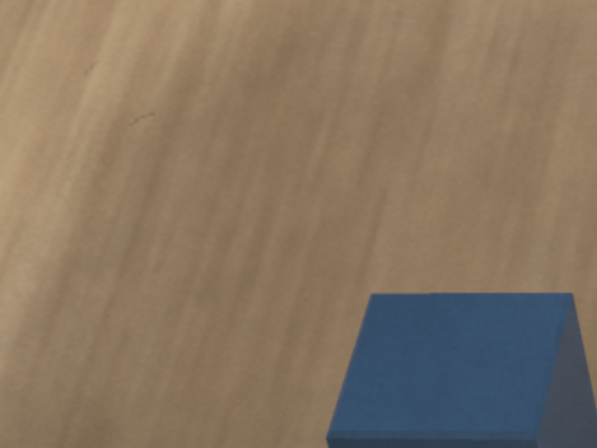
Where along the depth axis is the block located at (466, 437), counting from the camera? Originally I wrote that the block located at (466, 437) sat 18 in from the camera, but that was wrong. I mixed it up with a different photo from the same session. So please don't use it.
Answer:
approx. 16 in
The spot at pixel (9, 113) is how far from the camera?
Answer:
approx. 20.6 in
